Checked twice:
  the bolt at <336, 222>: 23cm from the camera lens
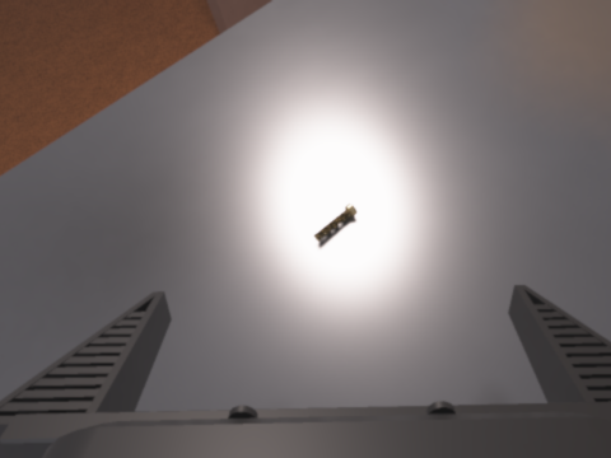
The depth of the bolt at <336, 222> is 23cm.
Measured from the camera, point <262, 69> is 33.3cm away.
